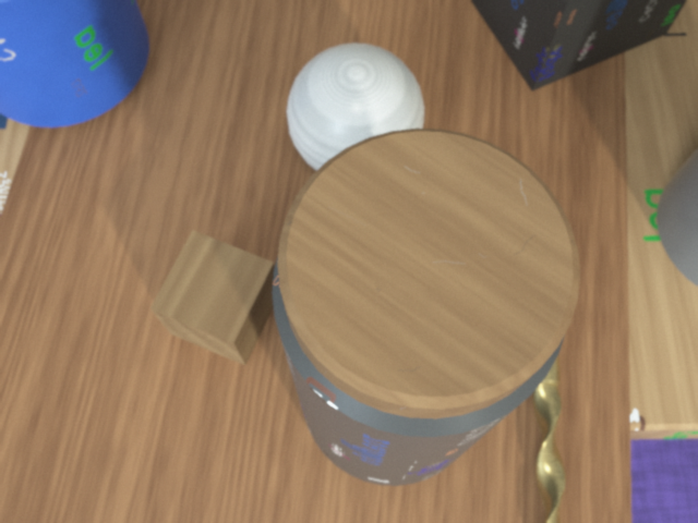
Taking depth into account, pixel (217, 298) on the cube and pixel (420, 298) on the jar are 13.6 cm apart.
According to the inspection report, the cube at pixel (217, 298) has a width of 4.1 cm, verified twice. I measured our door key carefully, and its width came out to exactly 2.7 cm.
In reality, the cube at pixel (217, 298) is 4.1 cm wide.
